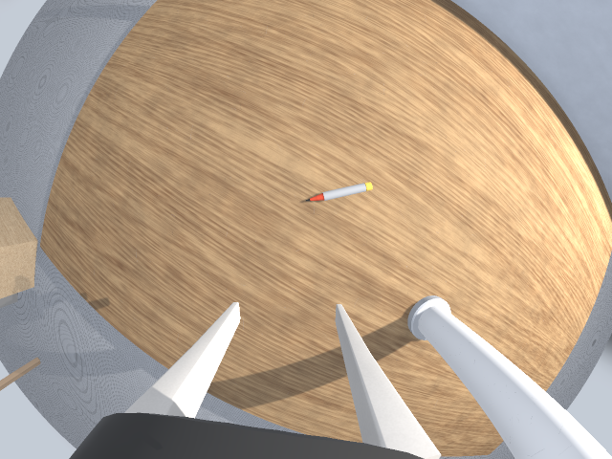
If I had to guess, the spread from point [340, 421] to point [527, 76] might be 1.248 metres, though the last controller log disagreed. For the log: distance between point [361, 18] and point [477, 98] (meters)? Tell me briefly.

Around 0.298 metres, point to point.

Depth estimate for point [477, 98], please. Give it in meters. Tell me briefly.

Close to 0.382 metres.

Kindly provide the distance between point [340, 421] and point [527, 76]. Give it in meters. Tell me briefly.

It comes to 1.006 metres.

